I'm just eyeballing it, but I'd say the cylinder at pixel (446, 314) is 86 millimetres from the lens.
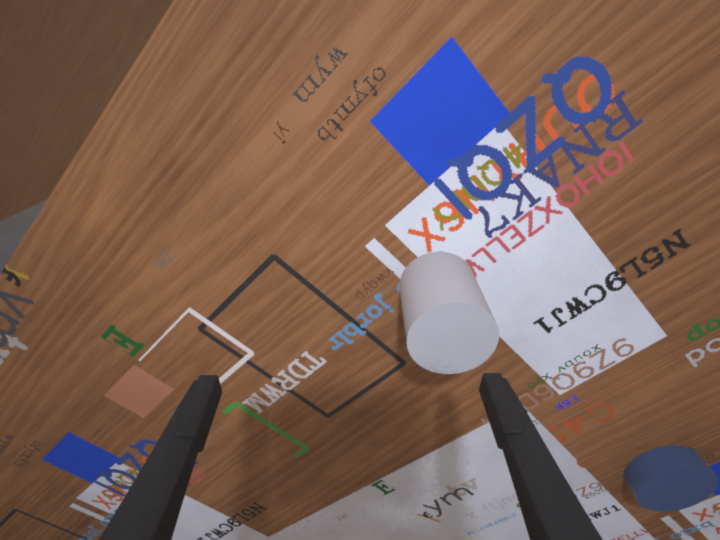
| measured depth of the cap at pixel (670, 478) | 194 millimetres. |
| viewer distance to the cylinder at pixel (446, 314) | 121 millimetres. |
